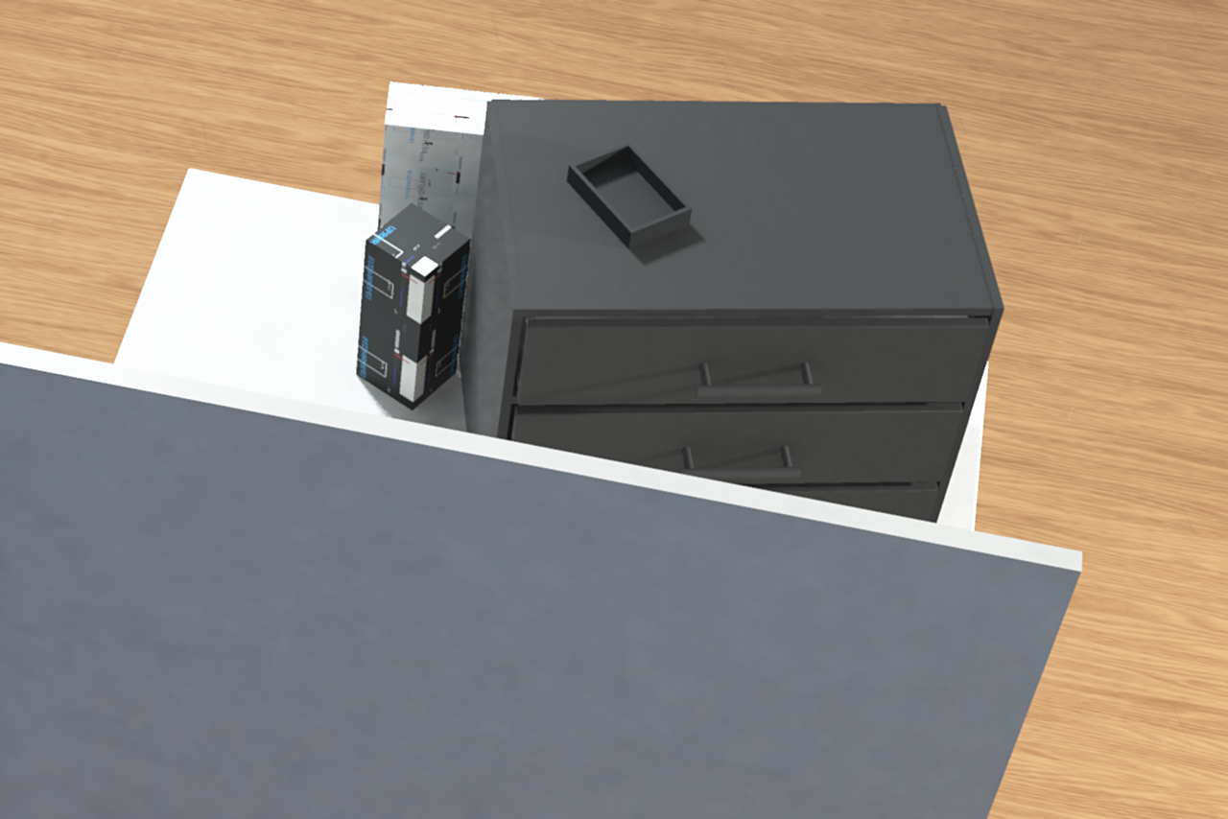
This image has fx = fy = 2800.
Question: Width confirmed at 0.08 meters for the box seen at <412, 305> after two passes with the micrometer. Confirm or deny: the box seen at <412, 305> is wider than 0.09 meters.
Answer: no

